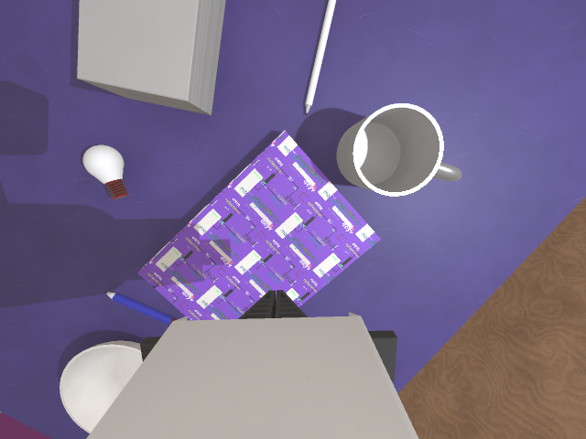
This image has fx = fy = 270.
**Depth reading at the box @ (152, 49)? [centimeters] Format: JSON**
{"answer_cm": 20.4}

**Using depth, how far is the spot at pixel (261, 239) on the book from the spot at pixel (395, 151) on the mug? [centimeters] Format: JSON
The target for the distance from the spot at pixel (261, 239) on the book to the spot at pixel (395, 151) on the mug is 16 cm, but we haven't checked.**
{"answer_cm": 16.7}

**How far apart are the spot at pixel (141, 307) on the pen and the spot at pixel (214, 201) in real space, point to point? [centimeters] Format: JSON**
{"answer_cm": 16.1}

